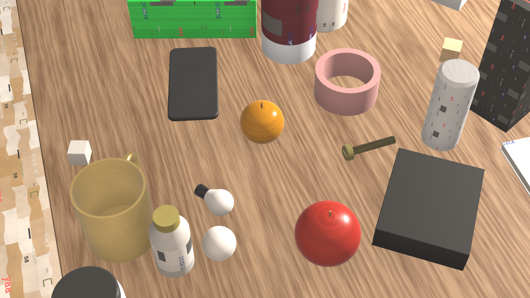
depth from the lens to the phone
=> 102.3 cm
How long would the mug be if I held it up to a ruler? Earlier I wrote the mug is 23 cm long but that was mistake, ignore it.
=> 13.1 cm
